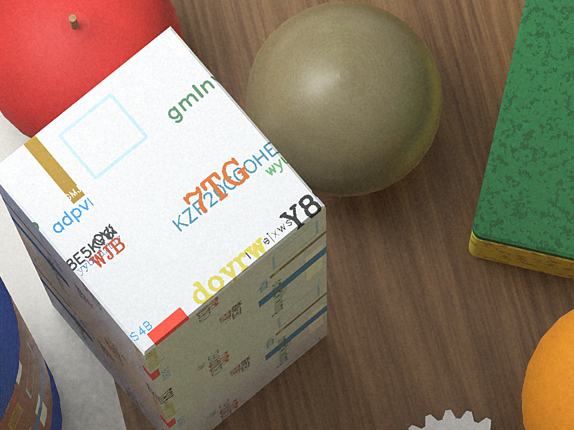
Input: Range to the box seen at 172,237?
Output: Depth: 36.1 inches.
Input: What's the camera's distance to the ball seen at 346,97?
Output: About 42.4 inches.
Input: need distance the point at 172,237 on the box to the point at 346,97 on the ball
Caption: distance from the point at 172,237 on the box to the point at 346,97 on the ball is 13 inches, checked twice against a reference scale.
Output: Straight line: 13 inches.
